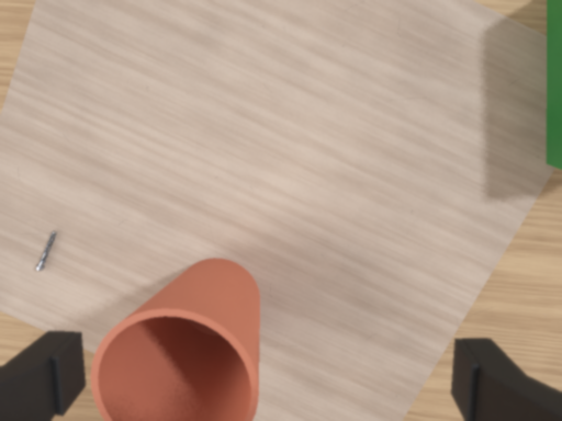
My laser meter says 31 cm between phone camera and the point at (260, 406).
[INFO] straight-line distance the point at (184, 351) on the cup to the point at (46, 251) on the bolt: 9 cm
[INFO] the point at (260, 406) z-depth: 31 cm
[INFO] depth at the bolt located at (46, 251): 29 cm
